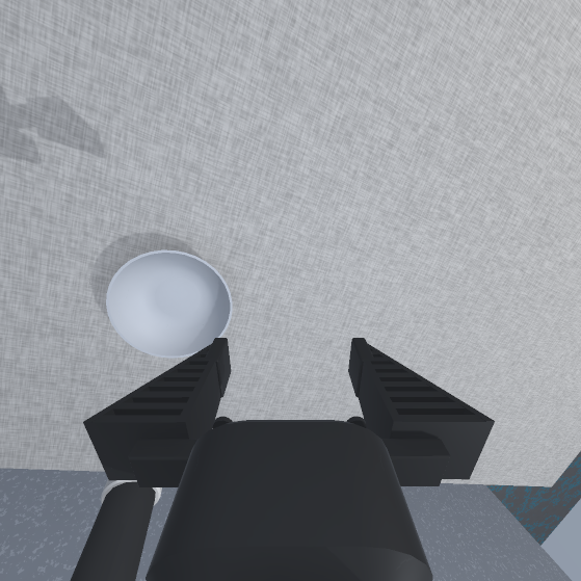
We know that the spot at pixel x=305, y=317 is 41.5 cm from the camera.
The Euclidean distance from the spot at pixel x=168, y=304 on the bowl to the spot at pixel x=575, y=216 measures 72.1 cm.
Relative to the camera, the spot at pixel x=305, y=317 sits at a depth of 41.5 cm.
